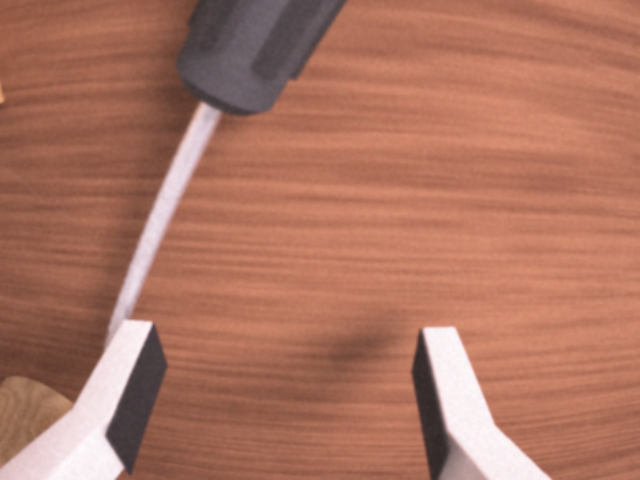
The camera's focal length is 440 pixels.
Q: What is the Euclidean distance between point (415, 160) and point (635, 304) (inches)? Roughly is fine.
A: roughly 4 inches
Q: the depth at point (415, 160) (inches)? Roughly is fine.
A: roughly 4 inches
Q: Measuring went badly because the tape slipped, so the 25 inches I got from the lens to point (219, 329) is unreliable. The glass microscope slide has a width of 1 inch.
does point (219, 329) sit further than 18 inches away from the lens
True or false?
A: false
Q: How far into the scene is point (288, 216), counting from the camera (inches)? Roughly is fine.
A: roughly 4 inches
